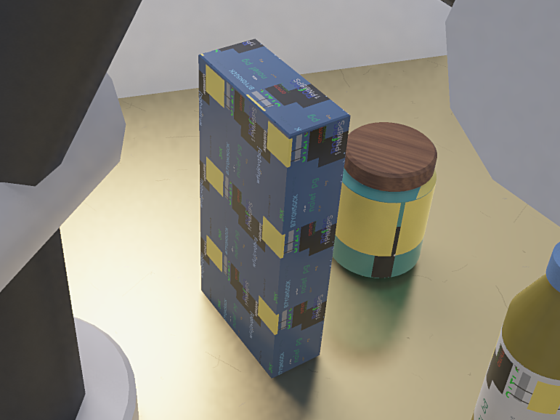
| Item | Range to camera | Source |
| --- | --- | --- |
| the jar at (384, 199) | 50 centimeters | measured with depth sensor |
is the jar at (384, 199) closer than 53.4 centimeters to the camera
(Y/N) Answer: Y
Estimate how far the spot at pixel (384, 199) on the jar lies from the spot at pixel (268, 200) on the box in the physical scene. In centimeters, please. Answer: 11.3 centimeters
